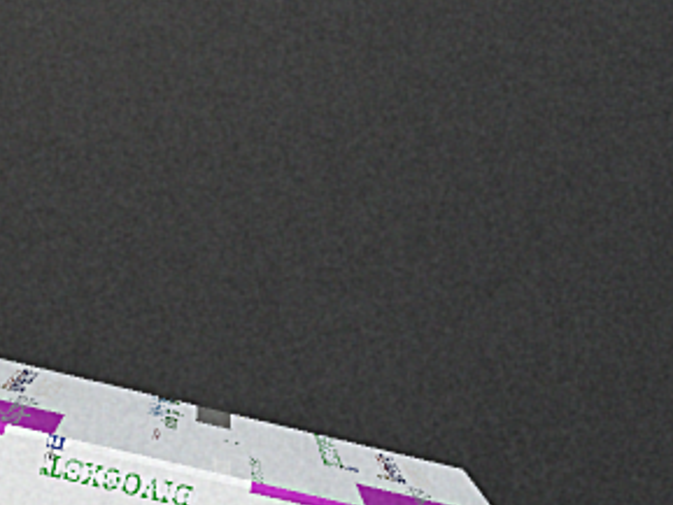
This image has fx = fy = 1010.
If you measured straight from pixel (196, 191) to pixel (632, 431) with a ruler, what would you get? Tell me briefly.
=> Close to 3.1 in.
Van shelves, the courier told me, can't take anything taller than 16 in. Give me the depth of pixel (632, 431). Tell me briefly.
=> Around 6.4 in.
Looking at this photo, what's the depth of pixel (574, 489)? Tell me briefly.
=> 6.4 in.
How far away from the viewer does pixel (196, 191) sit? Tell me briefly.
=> Somewhere near 6 in.
